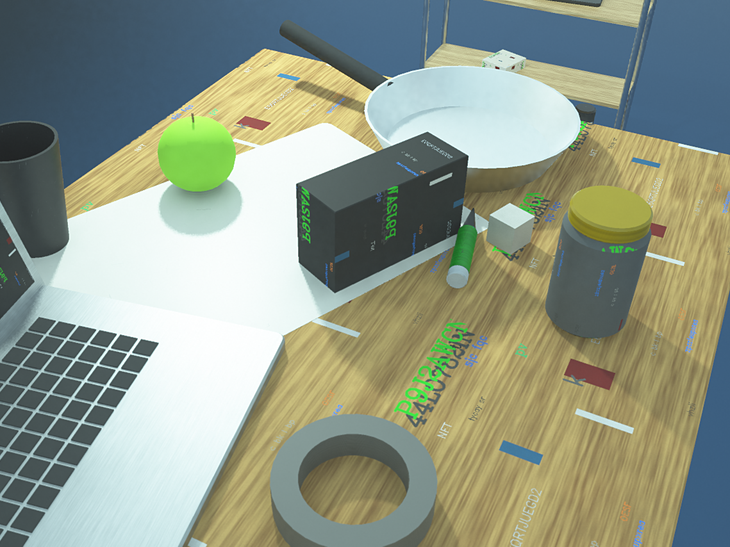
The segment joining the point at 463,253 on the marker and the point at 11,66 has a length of 223 cm.
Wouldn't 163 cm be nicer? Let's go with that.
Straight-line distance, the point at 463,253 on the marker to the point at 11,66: 223 cm.
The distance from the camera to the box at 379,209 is 74 cm.
